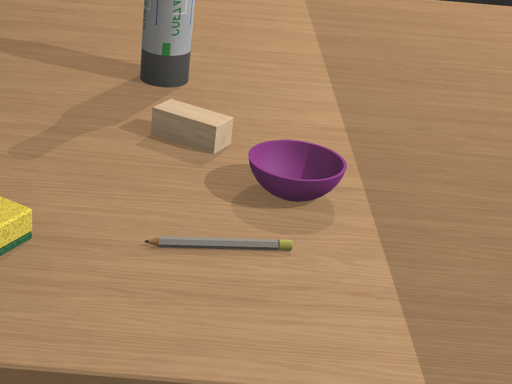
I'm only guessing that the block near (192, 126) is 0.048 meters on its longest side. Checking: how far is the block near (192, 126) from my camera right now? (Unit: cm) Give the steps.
True size ~ 8.6 cm
Edge pixels: (152, 114), (231, 138)
Size in pixels = sqrt((231 - 152)**2 + (138 - 114)**2) = 83 px
Focal length ~ 920 px
Depth = focal length * true size / size in pixels = 920 * 8.6 / 83 = 95.3 cm
